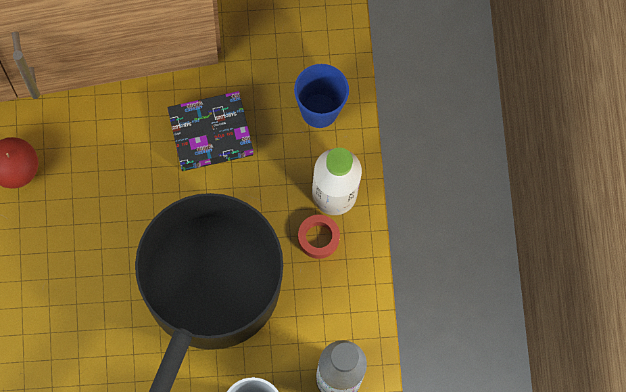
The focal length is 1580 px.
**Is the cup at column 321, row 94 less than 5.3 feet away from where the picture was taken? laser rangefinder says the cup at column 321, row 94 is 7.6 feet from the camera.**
No

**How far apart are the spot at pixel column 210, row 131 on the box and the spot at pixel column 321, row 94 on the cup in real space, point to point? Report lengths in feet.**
0.6 feet

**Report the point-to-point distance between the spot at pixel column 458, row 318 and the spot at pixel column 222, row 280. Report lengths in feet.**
3.3 feet

